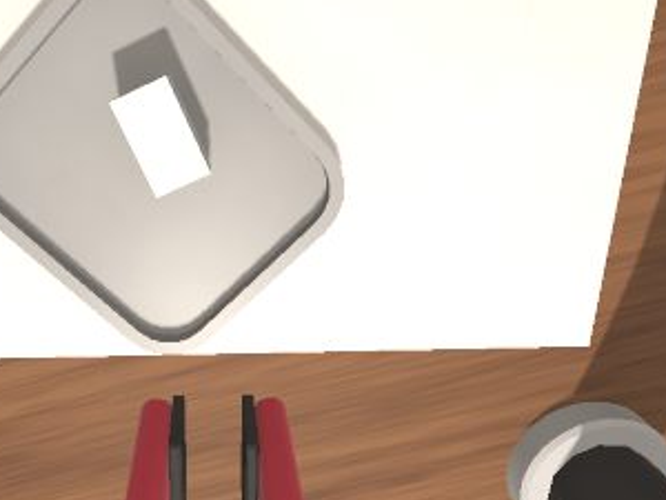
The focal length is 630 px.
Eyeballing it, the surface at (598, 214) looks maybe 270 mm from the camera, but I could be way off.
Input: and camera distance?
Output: 366 mm.
